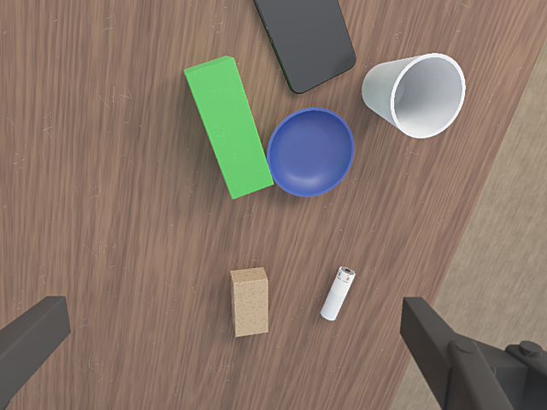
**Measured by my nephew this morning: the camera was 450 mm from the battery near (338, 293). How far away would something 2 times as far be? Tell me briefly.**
That comes to 900 mm.

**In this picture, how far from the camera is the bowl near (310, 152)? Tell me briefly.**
393 mm.

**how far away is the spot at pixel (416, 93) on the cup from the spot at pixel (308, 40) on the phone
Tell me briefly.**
It comes to 116 mm.

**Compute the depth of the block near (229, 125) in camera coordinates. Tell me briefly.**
315 mm from the camera.

